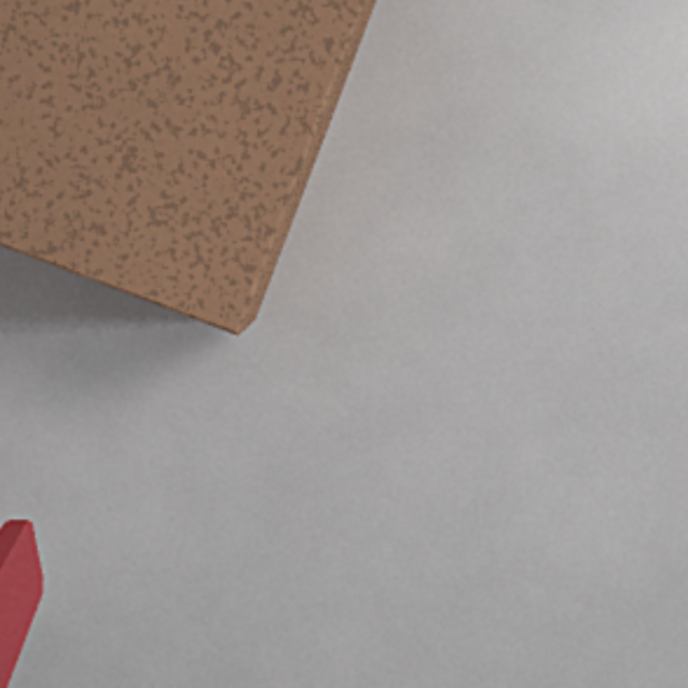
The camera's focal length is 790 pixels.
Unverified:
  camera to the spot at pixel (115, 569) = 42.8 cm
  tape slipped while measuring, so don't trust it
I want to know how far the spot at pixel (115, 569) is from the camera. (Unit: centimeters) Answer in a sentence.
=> The camera is separated from the spot at pixel (115, 569) by 22.1 cm.
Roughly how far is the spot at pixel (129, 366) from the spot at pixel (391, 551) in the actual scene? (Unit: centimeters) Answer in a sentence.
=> The Euclidean distance from the spot at pixel (129, 366) to the spot at pixel (391, 551) measures 8.9 cm.
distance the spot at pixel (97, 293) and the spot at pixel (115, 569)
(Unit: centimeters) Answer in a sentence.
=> The straight-line distance between the spot at pixel (97, 293) and the spot at pixel (115, 569) is 7.7 cm.
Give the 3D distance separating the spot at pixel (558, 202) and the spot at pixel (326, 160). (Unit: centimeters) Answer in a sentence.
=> The vector from the spot at pixel (558, 202) to the spot at pixel (326, 160) has a length of 6.5 cm.
